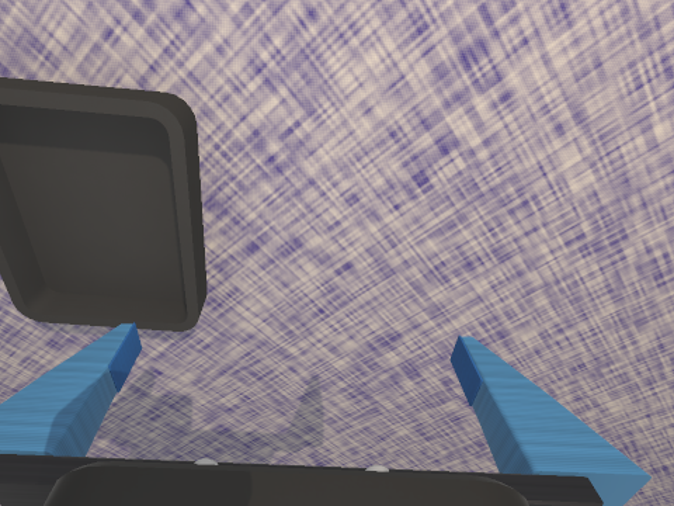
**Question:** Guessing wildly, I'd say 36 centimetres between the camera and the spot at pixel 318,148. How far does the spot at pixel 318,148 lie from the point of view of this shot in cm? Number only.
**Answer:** 19.3

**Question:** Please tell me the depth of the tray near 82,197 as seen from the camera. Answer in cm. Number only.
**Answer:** 19.1

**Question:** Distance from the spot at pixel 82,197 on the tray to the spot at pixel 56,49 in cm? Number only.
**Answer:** 7.4

